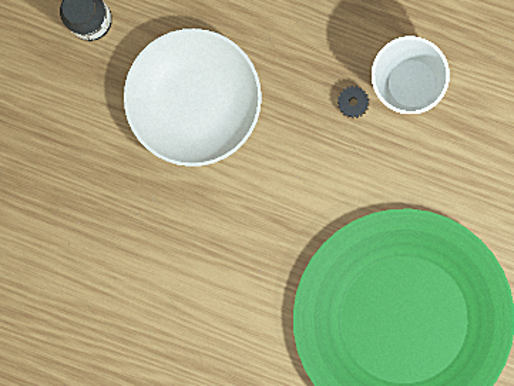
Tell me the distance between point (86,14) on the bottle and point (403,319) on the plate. About 1.4ft.
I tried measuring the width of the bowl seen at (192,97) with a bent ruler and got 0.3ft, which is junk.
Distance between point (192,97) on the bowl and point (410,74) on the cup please Just about 0.7ft.
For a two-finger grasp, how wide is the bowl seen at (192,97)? Looks like 0.4ft.
